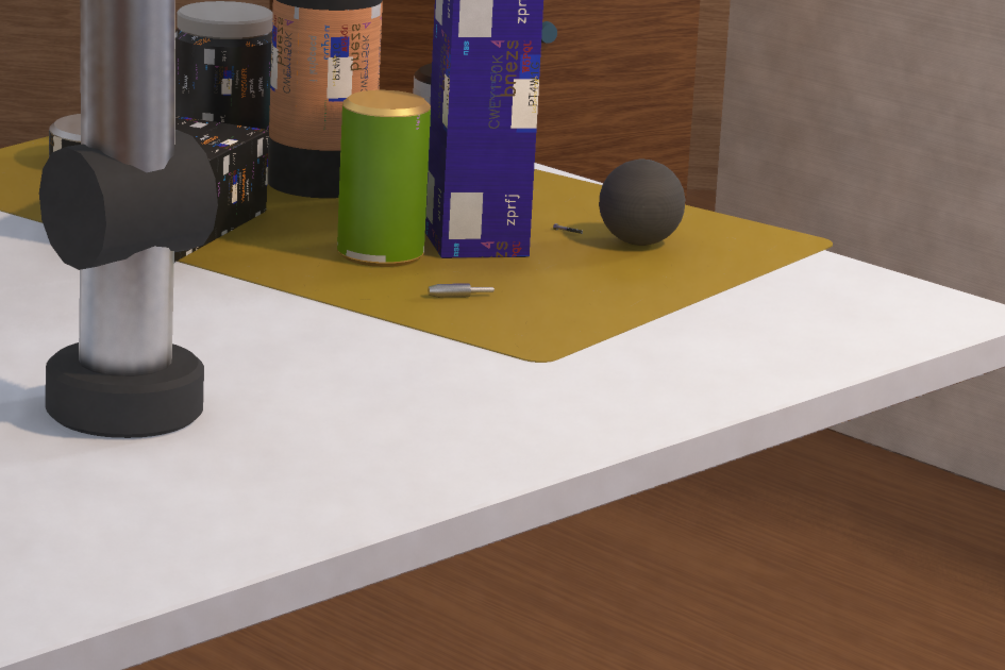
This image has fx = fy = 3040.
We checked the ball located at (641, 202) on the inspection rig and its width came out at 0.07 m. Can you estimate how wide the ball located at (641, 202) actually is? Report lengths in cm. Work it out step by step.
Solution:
Actual size ≈ 7.0 cm (as stated)
No estimate is needed, so the answer is 7.0 cm.
